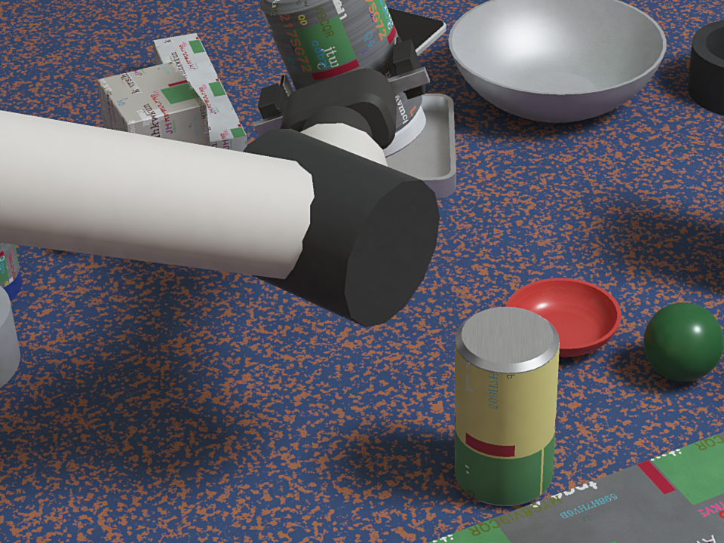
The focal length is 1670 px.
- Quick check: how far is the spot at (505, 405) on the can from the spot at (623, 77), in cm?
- 56.8 cm
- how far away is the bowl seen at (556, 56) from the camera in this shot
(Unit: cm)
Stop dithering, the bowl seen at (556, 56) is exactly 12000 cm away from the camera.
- Roughly 157.5 cm. The 12000 cm figure must have the wrong number or unit.
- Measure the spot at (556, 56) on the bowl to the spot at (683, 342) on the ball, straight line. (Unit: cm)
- 48 cm
